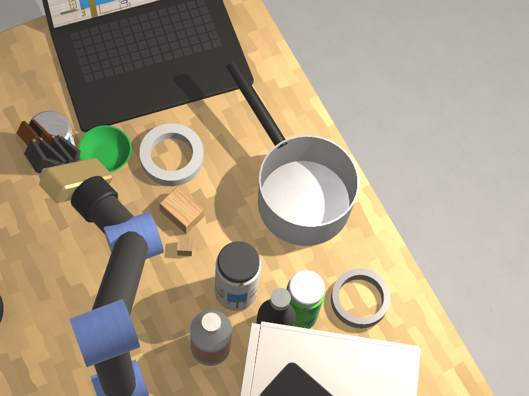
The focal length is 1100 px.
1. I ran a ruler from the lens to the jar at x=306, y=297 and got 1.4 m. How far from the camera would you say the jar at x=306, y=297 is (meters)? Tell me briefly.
The depth is 1.4 m.
